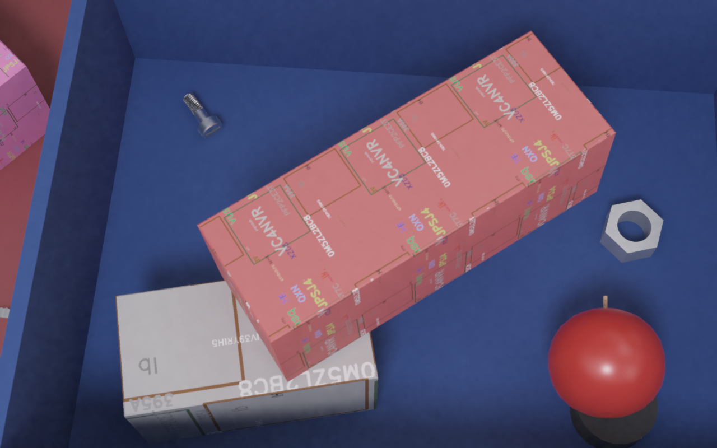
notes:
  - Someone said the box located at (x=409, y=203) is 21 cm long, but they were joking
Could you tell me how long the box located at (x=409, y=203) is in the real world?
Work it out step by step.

Depth ~ 55.4 cm
Edge pixels: (240, 305), (583, 93)
Size in pixels = sqrt((583 - 240)**2 + (305 - 93)**2) = 403 px
Focal length ~ 1120 px
Real size = depth * size in pixels / focal length = 55.4 * 403 / 1120 = 19.9 cm
